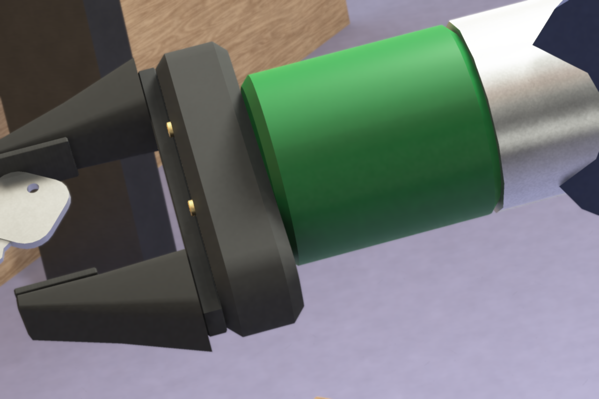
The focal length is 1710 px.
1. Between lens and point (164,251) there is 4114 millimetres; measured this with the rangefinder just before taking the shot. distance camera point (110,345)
~3934 millimetres
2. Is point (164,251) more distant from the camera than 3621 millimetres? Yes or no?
Yes
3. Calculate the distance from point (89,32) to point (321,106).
~3301 millimetres
